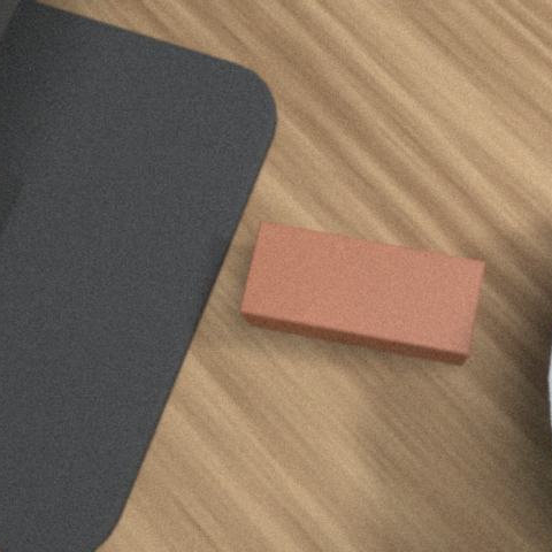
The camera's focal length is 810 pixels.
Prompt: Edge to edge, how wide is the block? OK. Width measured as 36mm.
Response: 36mm wide.

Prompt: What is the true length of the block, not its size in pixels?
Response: 74mm end to end.

